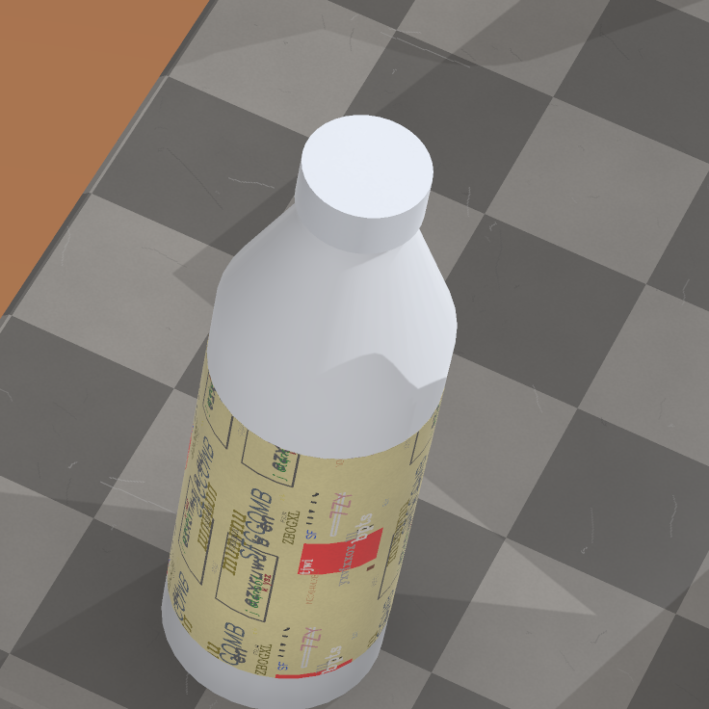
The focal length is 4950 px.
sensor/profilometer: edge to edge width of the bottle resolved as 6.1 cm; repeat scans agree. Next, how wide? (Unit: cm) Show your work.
Real span = 6.1 cm (given)
No estimate is needed, so the answer is 6.1 cm.
